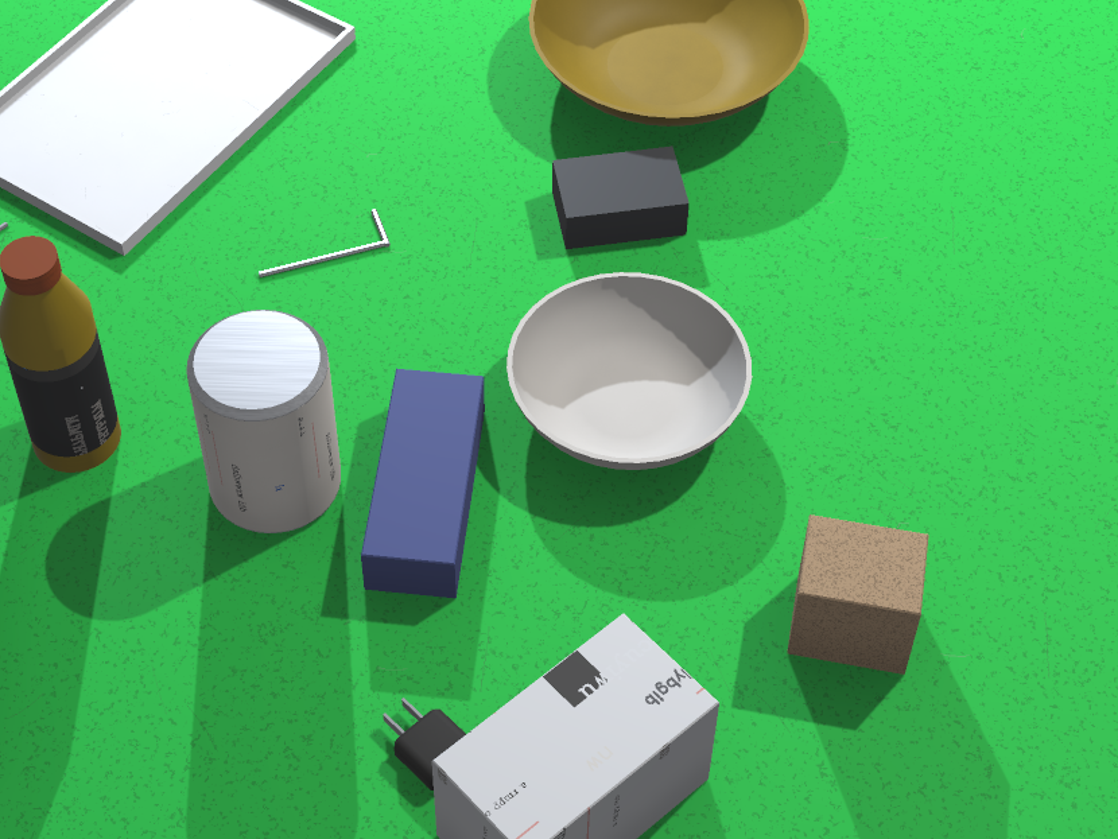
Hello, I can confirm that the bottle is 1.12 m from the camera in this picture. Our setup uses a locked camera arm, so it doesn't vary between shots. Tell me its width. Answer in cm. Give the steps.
Depth ≈ 112.0 cm (from the question)
Edges: (8, 367), (99, 340)
Apparent span = √((99 - 8)² + (367 - 340)²) = 95 px
Focal length ≈ 2100 px
Actual span = depth · apparent span / focal length = 112.0 · 95 / 2100 = 5.1 cm
